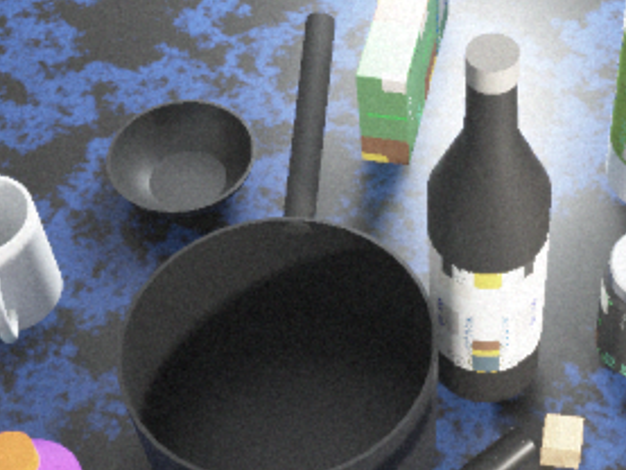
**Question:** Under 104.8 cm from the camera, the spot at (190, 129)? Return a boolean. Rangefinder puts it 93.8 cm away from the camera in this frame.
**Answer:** True.

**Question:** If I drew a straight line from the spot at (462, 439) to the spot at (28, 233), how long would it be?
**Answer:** 27.4 cm.

